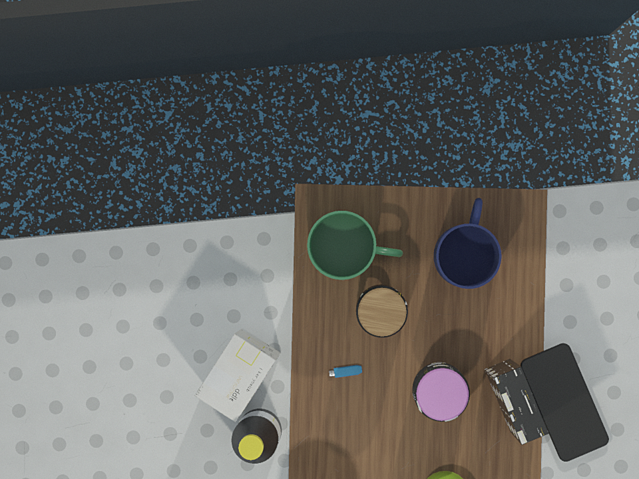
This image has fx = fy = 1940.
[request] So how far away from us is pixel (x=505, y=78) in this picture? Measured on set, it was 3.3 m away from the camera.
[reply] 3.3 m
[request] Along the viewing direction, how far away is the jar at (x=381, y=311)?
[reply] 2.56 m
